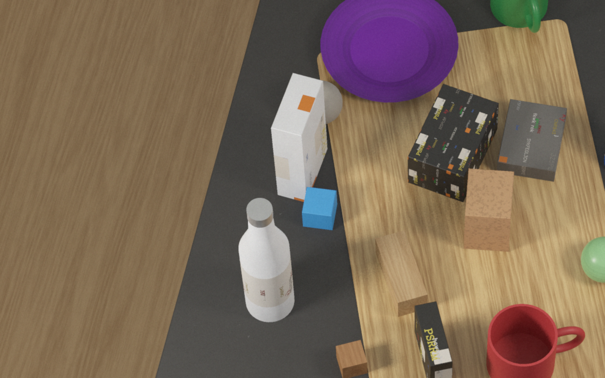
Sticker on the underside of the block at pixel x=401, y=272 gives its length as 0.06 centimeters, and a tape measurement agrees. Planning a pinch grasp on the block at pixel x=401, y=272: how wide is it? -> About 4 centimeters.
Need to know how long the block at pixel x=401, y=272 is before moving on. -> That 0.06 centimeters doesn't fit this picture. I'd estimate 10 centimeters.
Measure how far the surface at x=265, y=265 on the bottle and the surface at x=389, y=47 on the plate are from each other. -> About 44 centimeters.
